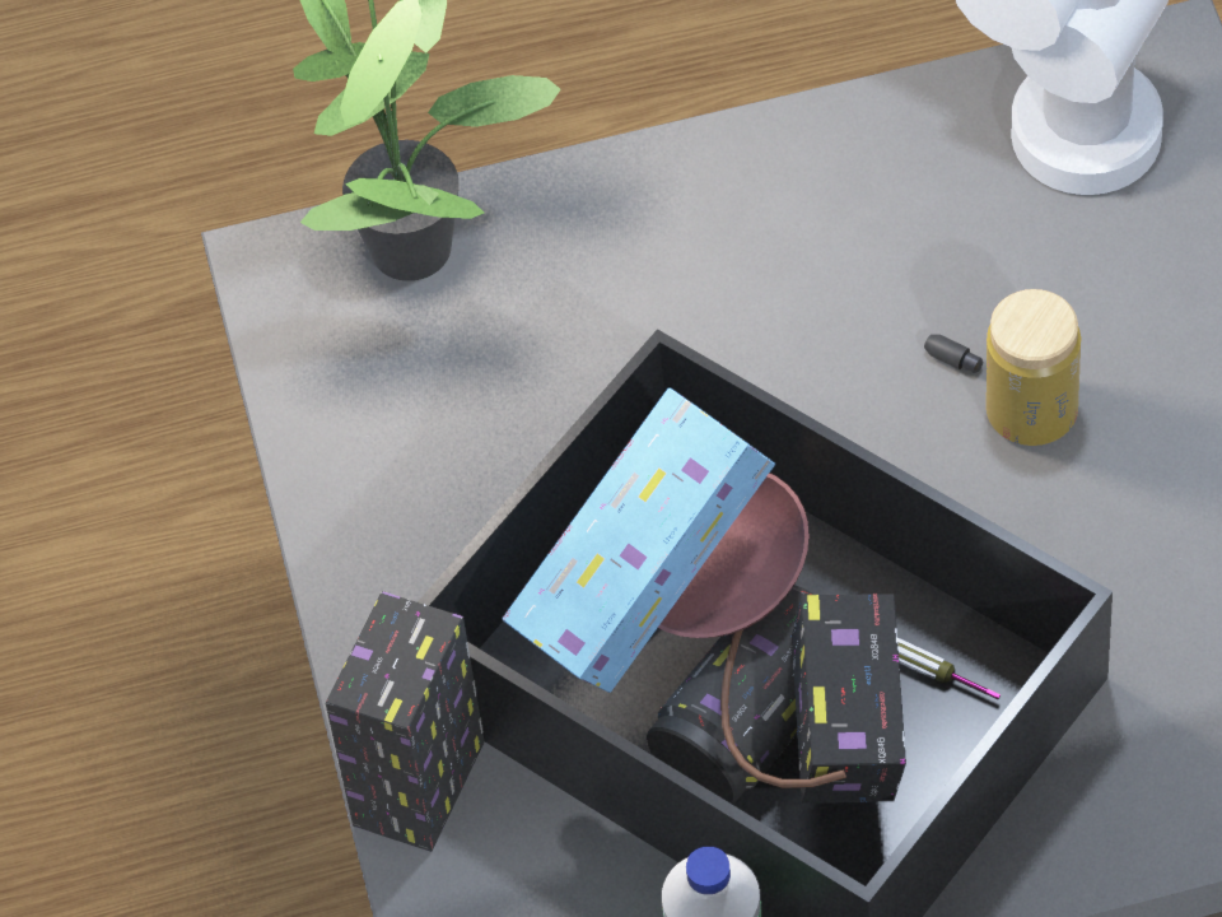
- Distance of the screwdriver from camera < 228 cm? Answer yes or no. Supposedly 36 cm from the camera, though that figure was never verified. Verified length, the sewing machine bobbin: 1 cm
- no
